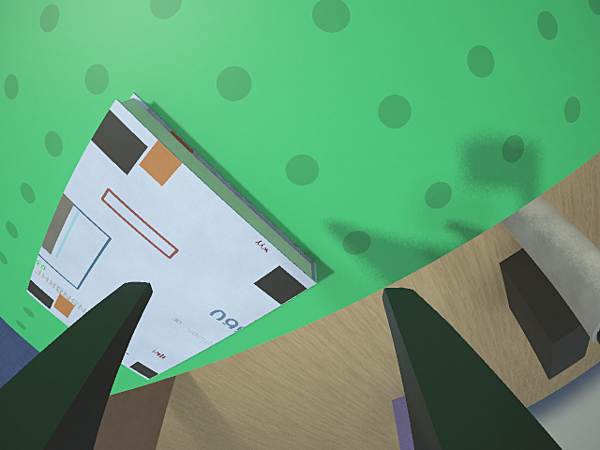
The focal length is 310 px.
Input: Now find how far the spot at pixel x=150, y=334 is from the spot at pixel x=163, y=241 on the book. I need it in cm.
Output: 9.8 centimeters.
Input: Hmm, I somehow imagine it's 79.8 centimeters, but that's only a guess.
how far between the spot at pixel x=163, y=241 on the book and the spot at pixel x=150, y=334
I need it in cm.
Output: 9.8 centimeters.
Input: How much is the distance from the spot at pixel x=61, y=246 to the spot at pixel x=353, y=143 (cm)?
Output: 20 centimeters.
